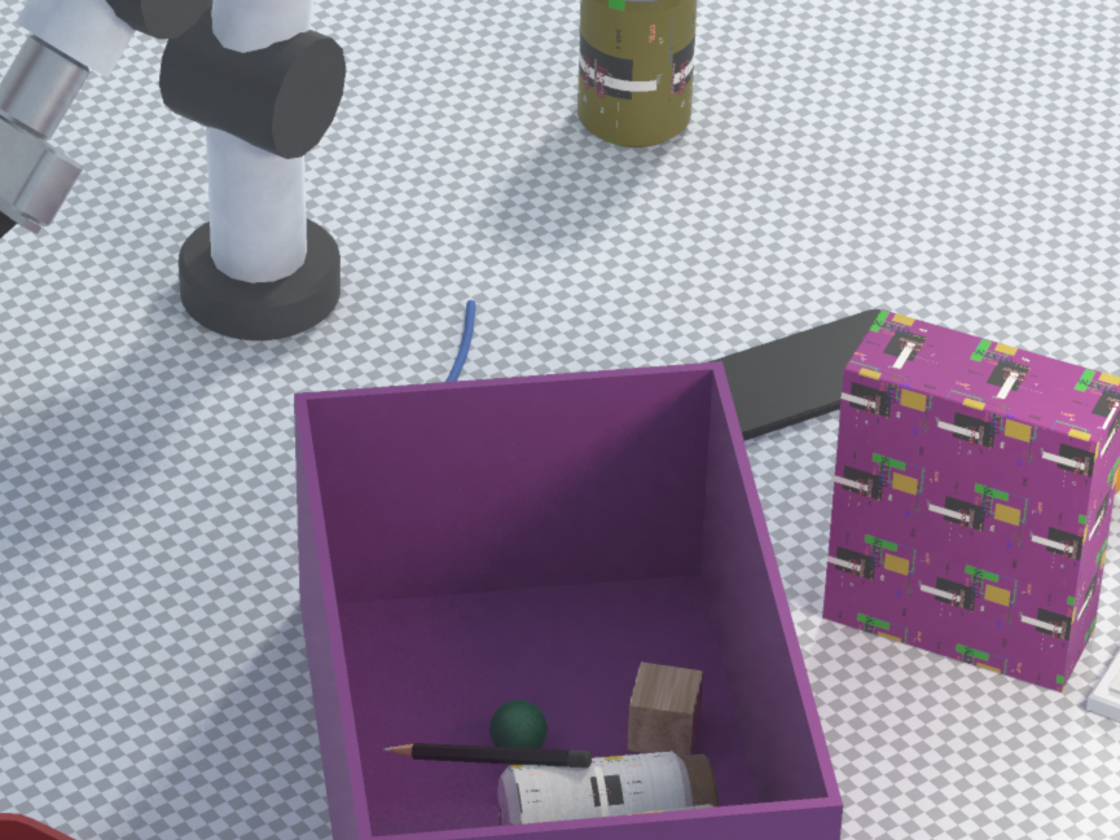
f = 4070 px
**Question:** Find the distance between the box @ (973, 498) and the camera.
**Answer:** approx. 8 feet

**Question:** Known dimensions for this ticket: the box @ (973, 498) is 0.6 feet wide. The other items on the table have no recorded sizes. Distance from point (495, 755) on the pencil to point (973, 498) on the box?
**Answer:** approx. 1.2 feet

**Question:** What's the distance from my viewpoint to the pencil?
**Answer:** approx. 8.3 feet

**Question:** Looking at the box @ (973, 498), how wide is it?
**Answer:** 0.6 feet

